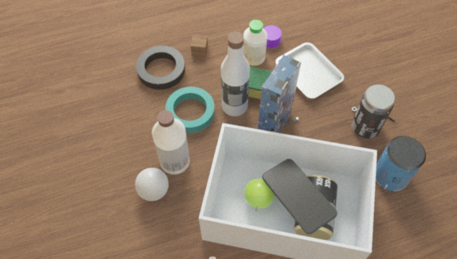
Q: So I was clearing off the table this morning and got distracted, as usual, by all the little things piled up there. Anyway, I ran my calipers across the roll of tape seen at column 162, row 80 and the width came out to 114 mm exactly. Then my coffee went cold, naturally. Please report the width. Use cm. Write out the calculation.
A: Actual size ≈ 11.4 cm (your figure)
So the width is 11.4 cm.
